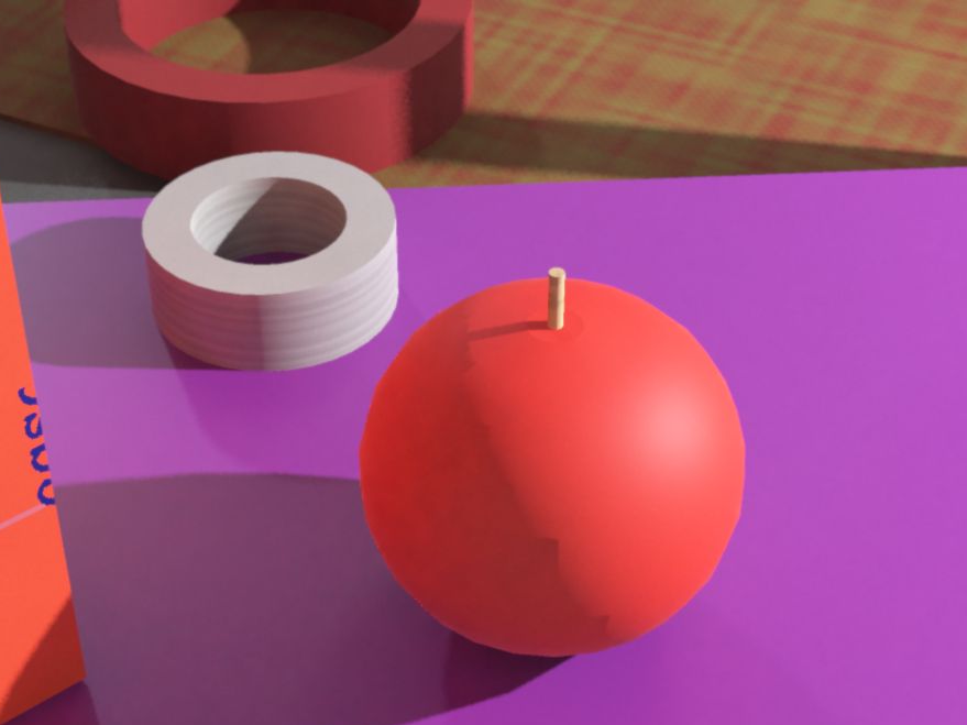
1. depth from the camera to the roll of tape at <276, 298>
15.7 inches
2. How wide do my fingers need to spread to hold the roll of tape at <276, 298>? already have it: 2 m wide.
It looks closer to 2 inches, so I'd double-check that 2 m.
